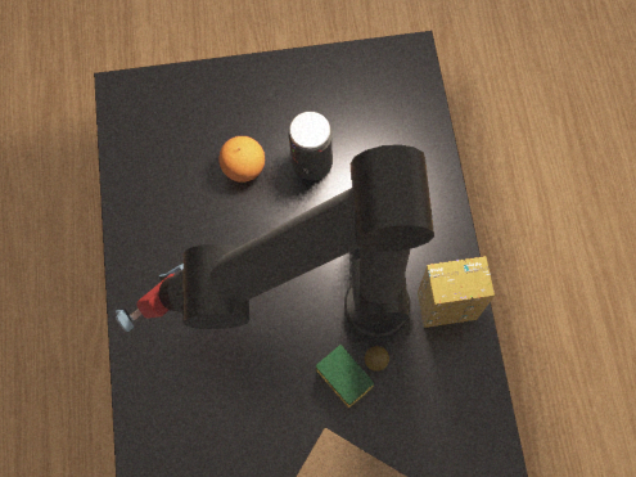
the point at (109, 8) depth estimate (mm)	2331
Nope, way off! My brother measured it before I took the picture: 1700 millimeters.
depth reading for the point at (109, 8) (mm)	1700
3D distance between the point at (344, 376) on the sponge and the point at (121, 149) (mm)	448
